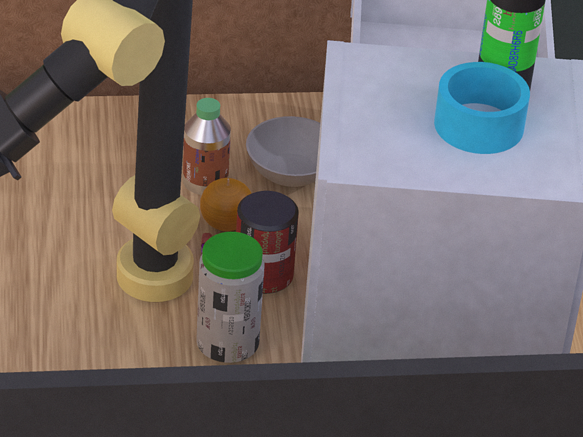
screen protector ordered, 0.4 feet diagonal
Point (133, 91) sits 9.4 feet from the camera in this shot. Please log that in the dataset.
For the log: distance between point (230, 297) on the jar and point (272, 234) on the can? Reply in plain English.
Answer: It comes to 0.4 feet.
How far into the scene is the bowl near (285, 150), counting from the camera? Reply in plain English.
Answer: Depth: 8.9 feet.
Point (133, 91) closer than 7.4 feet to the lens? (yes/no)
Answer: no
